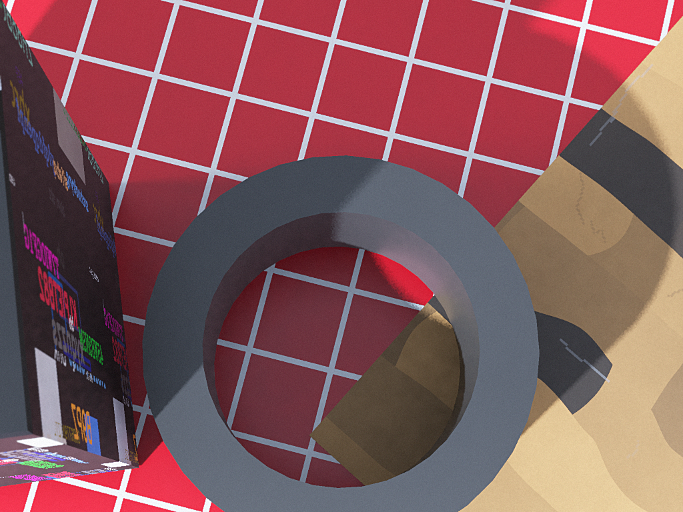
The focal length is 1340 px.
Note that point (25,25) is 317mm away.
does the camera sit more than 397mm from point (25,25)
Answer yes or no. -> no
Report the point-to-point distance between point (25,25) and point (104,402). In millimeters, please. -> 107mm
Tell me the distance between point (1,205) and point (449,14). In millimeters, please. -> 160mm
